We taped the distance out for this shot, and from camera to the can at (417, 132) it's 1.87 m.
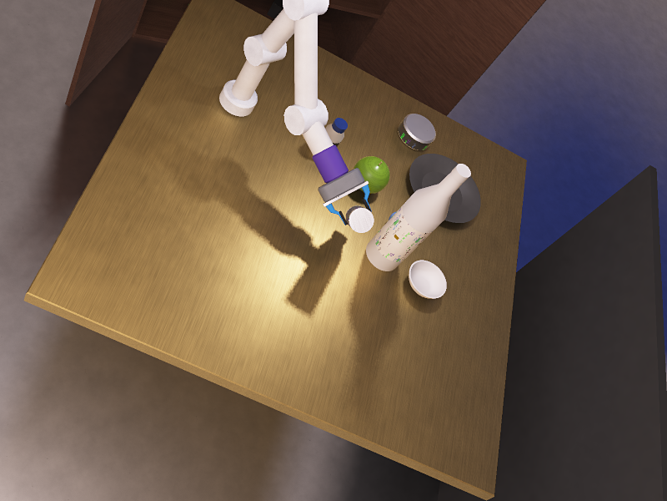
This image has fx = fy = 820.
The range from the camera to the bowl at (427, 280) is 1.7 m.
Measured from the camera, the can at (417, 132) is 1.87 m away.
